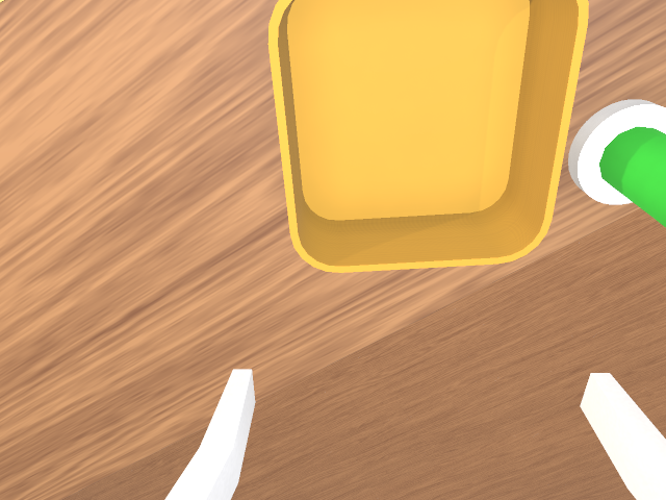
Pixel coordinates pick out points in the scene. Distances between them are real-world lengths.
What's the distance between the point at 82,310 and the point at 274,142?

around 0.282 m

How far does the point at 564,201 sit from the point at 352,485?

around 1.764 m

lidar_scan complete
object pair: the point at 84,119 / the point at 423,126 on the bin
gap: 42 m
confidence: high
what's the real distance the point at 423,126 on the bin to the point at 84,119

Roughly 0.291 m. The 42 m figure must have the wrong number or unit.

